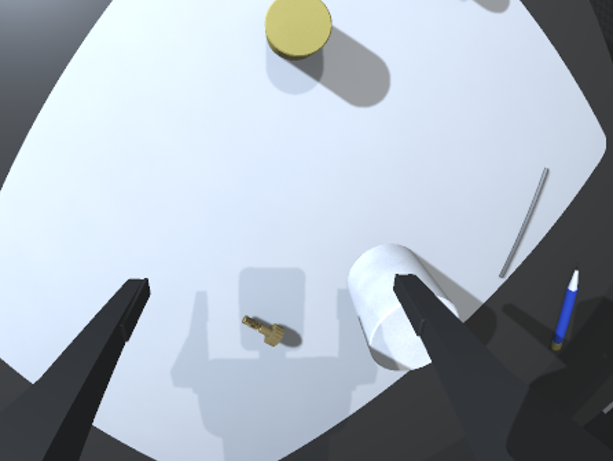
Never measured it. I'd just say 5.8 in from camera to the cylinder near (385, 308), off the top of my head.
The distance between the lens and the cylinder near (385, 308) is 6.8 in.
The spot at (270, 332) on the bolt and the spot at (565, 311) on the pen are 9.6 in apart.
